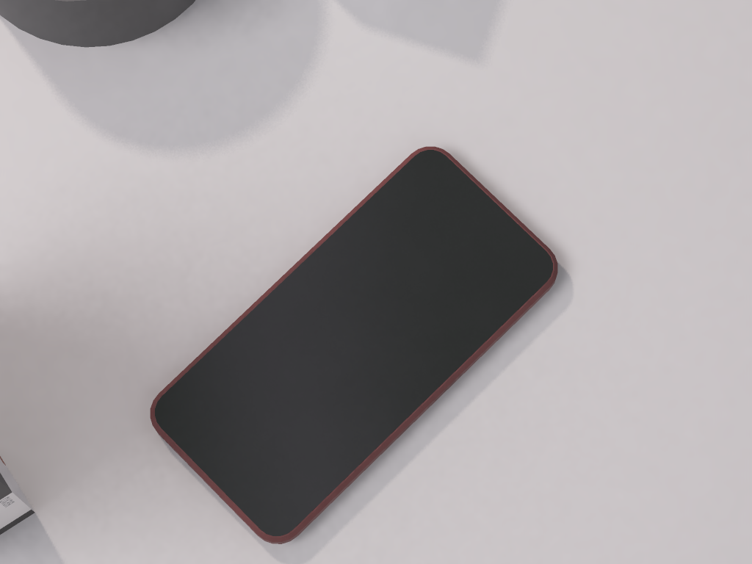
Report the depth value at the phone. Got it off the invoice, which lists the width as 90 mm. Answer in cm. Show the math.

Real span ≈ 9.0 cm (given)
Opposite edges: (286, 272), (423, 412)
Span in the image = √((423 - 286)² + (412 - 272)²) = 196 px
Focal length ≈ 2180 px
Depth = focal length × real span / span in the image = 2180 × 9.0 / 196 = 100.1 cm
